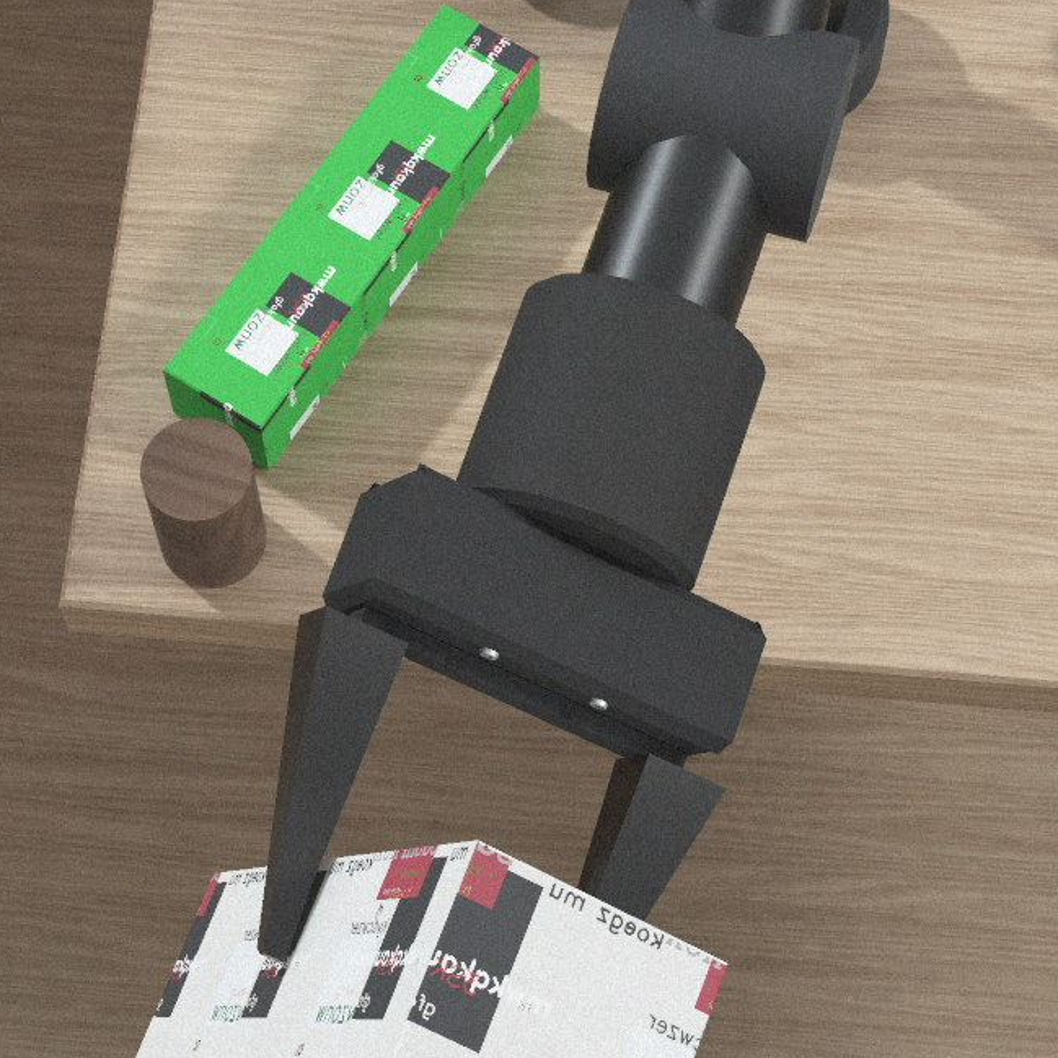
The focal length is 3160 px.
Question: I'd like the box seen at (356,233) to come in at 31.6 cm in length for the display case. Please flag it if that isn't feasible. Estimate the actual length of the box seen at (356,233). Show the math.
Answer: Depth ≈ 116.0 cm
Opposite edges: (216, 419), (502, 37)
Size in pixels = √((502 − 216)² + (419 − 37)²) = 477 px
Actual size = depth × size in pixels ÷ focal length = 116.0 × 477 ÷ 3160 = 17.5 cm
